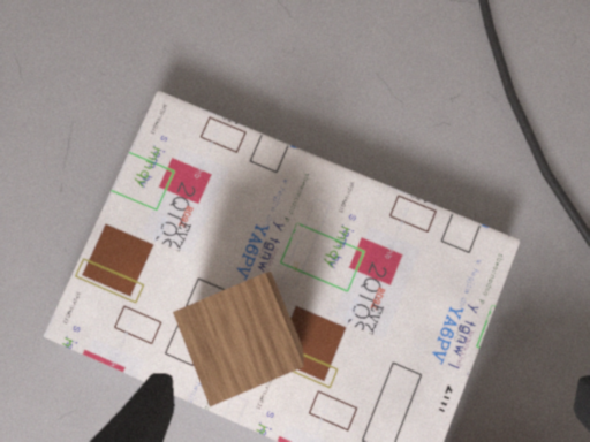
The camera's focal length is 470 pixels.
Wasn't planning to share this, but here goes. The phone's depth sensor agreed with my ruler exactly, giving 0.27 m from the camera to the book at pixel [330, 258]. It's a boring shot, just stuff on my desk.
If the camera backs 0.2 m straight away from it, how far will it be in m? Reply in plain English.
That comes to 0.47 m.

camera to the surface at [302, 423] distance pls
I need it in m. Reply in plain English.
0.262 m.

